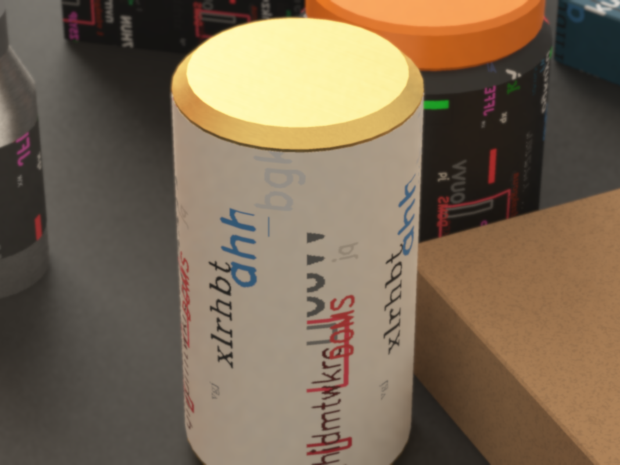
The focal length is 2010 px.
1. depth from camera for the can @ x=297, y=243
approximately 20.3 inches
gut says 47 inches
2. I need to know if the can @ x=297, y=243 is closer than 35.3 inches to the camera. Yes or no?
yes
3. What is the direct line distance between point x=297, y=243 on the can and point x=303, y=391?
approximately 1.9 inches
